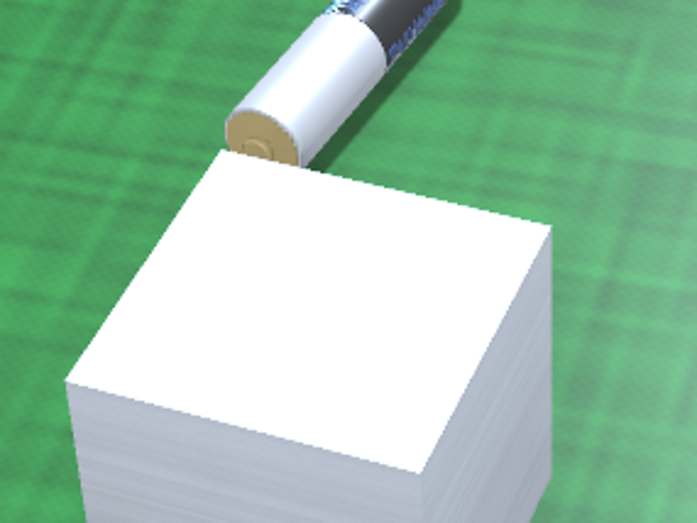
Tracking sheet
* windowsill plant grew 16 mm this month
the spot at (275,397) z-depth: 264 mm
